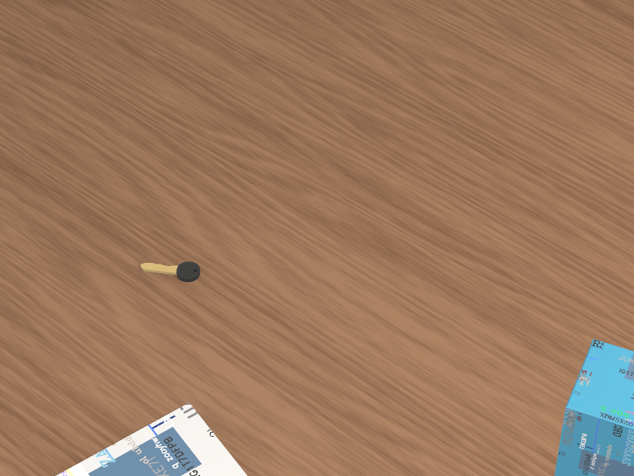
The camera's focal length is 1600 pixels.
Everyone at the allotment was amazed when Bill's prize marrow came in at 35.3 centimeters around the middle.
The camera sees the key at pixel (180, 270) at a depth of 130.2 centimeters.
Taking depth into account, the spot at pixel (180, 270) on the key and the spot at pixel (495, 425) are 29 centimeters apart.
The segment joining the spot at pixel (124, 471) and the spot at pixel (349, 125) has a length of 41.3 centimeters.
